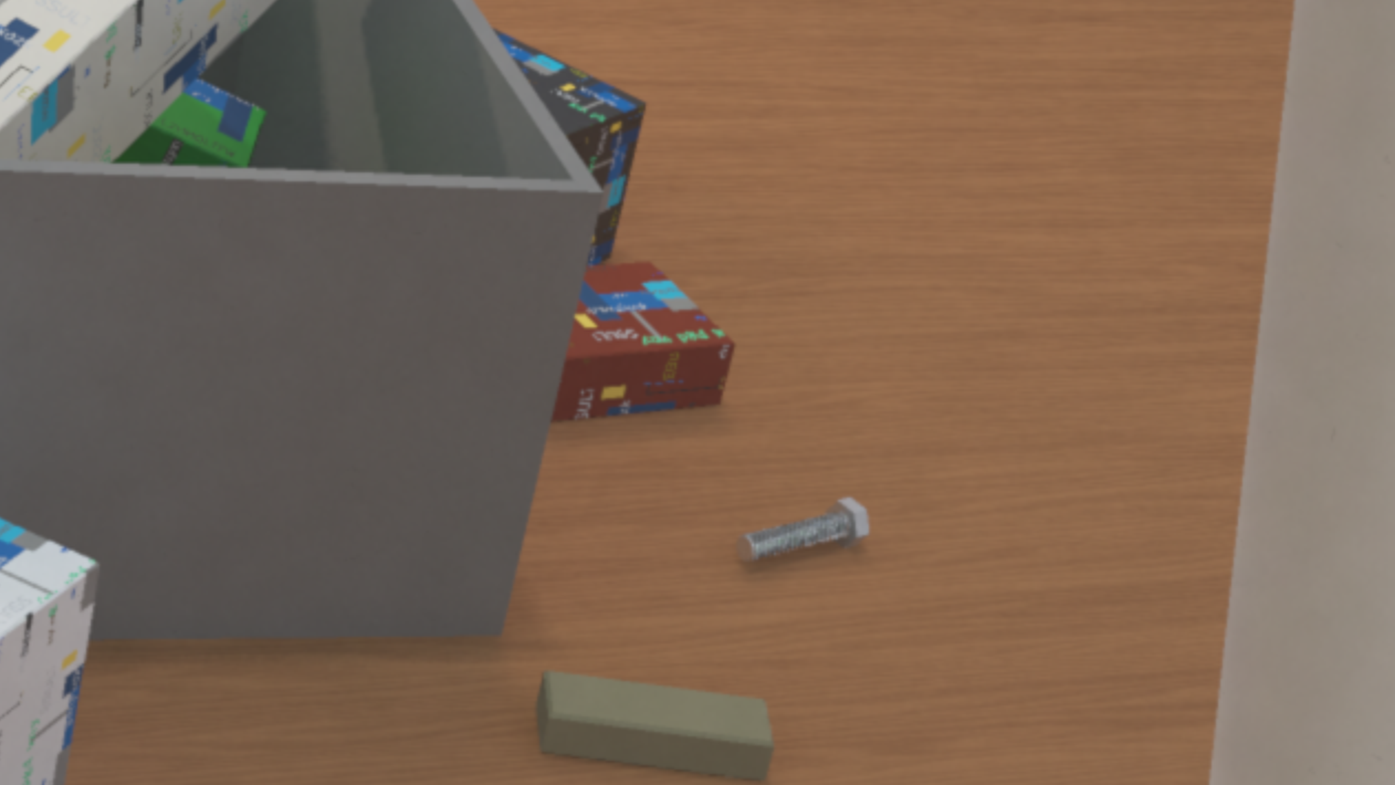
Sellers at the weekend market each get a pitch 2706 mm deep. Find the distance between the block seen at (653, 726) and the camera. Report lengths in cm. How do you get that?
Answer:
True span ≈ 2.8 cm
Edges: (649, 767), (660, 685)
Span in the image = √((660 - 649)² + (767 - 685)²) = 83 px
Focal length ≈ 3580 px
Depth = focal length · true span / span in the image = 3580 · 2.8 / 83 = 120.8 cm
